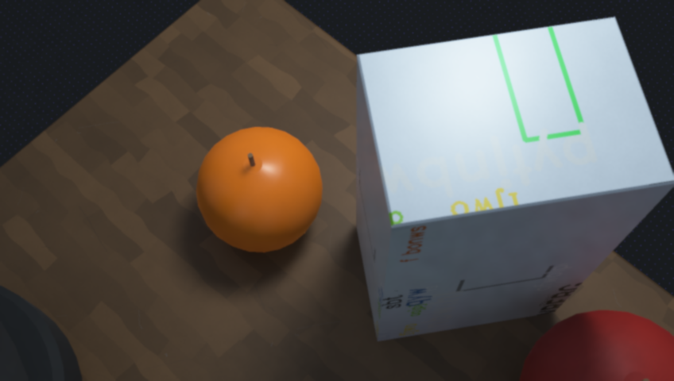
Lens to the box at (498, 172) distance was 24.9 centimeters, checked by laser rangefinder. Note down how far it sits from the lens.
It's 24.9 centimeters away.
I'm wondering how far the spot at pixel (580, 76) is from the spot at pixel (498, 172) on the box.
Straight line: 4.8 centimeters.
